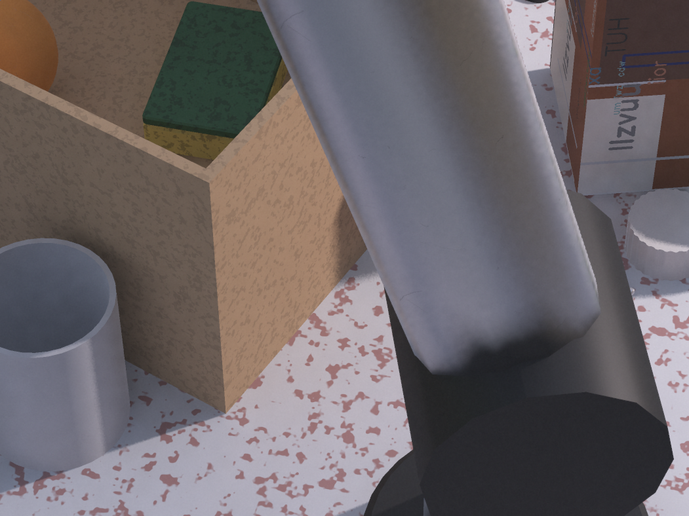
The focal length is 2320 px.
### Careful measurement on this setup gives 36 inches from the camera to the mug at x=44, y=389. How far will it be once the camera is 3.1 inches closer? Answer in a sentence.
That would be 32.9 inches.

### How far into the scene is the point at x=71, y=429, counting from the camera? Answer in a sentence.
The camera is separated from the point at x=71, y=429 by 36.9 inches.

